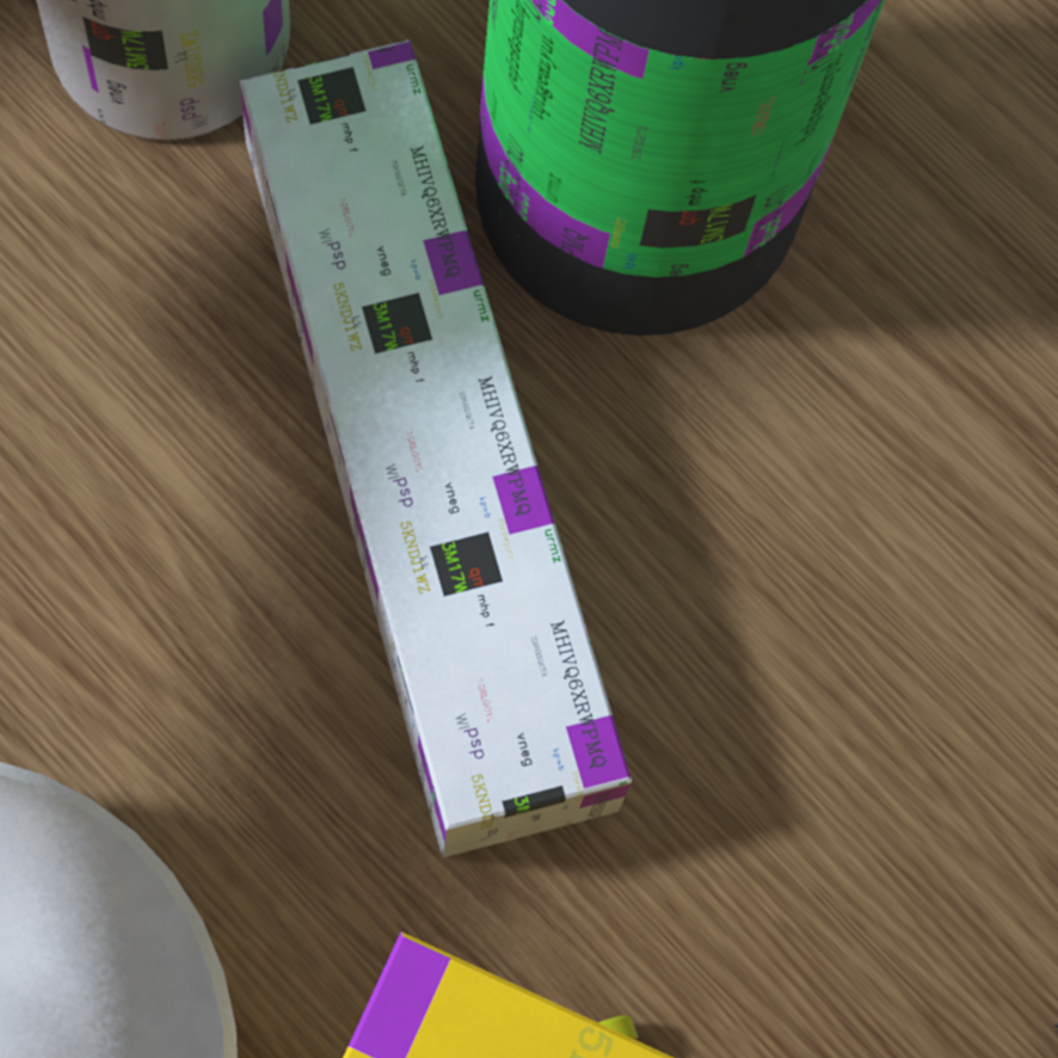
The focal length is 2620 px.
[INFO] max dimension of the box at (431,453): 8 in
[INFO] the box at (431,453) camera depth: 25.2 in
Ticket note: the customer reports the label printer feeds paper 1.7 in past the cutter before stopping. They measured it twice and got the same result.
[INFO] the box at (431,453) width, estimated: 1.9 in
